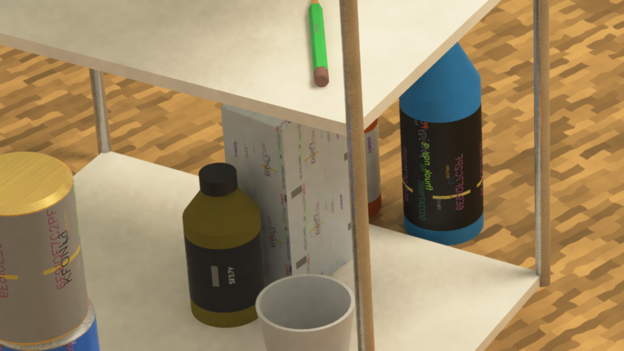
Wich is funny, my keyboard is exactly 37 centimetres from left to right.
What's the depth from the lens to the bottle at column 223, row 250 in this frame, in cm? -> 202
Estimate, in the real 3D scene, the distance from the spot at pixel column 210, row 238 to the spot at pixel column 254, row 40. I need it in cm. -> 23
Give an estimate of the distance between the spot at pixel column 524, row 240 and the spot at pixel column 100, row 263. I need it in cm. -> 36
